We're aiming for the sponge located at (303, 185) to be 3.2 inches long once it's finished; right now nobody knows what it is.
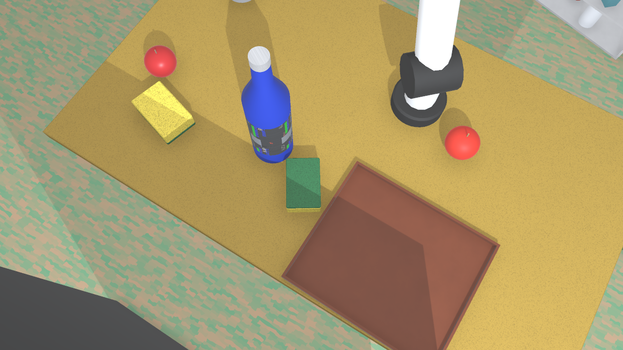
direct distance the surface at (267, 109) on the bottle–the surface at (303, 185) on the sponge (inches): 7.4
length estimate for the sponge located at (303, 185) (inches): 3.9
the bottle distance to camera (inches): 29.7
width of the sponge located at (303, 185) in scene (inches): 2.4
